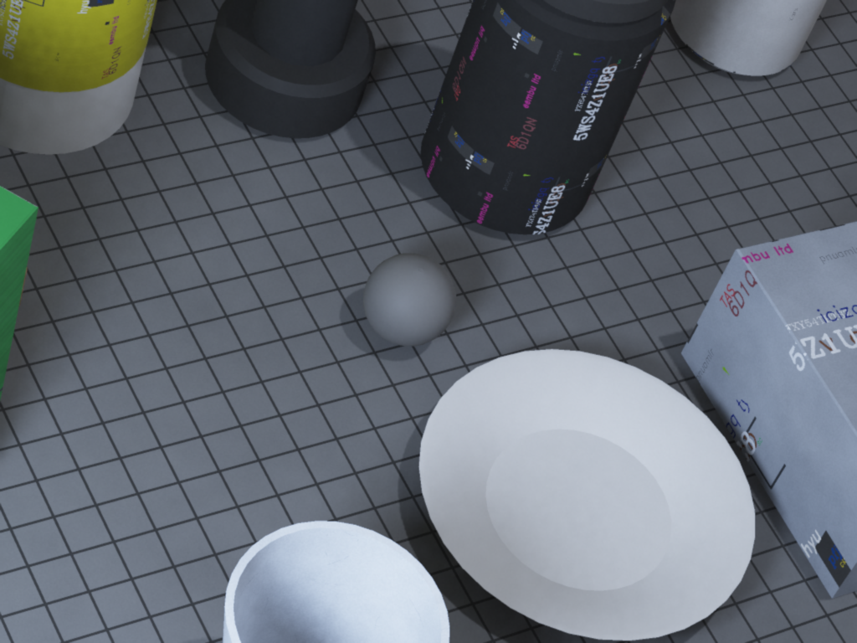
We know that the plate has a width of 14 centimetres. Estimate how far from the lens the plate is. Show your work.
Actual size: about 14.0 cm (from the question)
Endpoints: (430, 416), (743, 573)
Apparent size = sqrt((743 - 430)^2 + (573 - 416)^2) = 350 px
Focal length: about 2540 px
Distance from the camera = focal length * actual size / apparent size = 2540 * 14.0 / 350 = 101.6 cm
